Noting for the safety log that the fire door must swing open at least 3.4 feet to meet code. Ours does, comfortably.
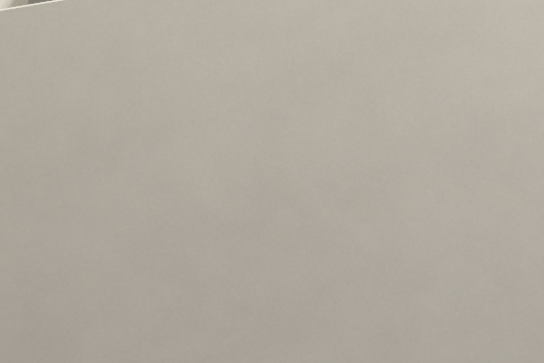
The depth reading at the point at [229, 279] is 7.4 feet.
